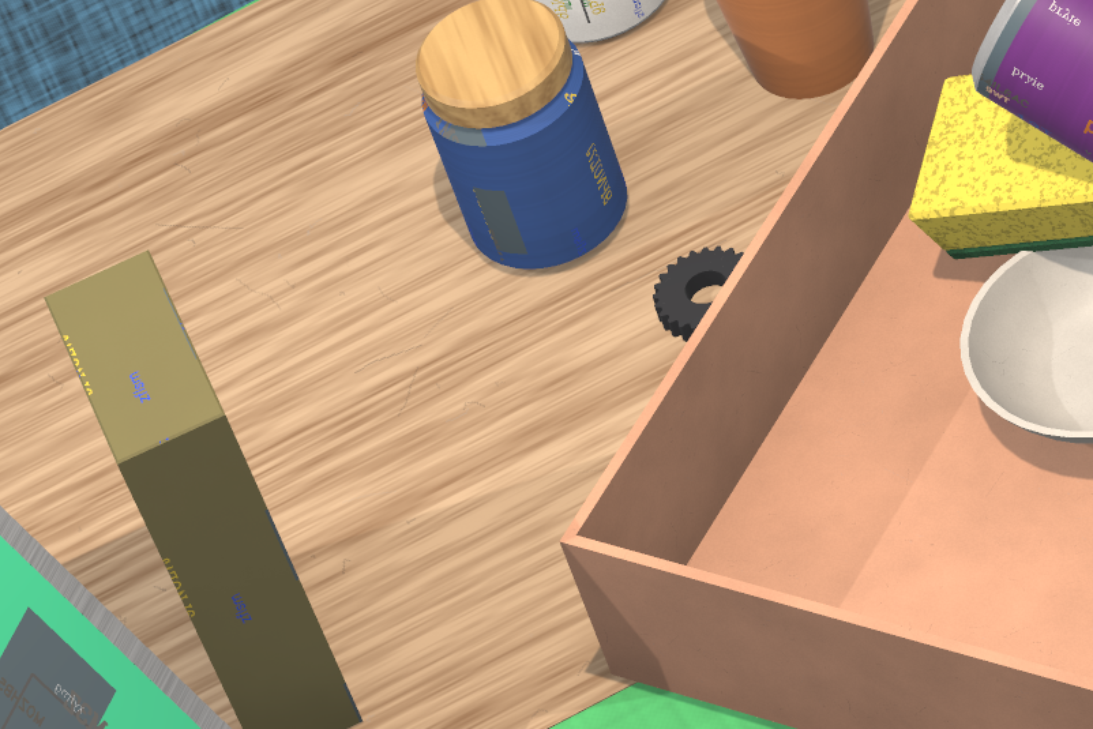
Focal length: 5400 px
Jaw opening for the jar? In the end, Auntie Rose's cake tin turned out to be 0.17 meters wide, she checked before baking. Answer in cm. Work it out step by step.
Distance ≈ 202.6 cm
Endpoints: (441, 160), (597, 105)
Apparent size = √((597 - 441)² + (160 - 105)²) = 165 px
Actual size = distance × apparent size / focal length = 202.6 × 165 / 5400 = 6.2 cm
